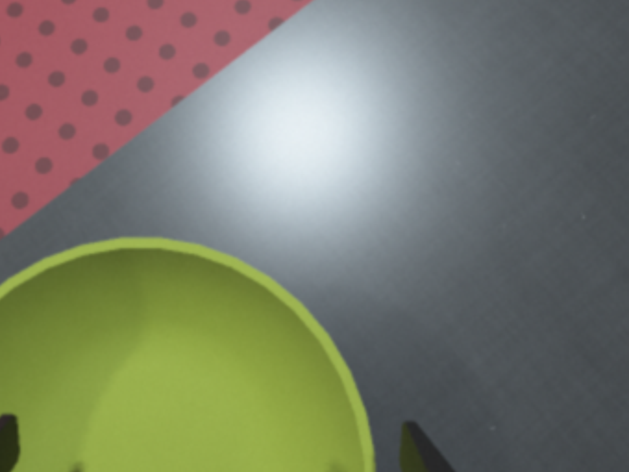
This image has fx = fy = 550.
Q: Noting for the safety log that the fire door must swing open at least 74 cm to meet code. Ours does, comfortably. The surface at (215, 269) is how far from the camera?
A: Maybe 16.2 cm.
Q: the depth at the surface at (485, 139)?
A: Roughly 20.3 cm.
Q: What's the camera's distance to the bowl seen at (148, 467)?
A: About 17.4 cm.
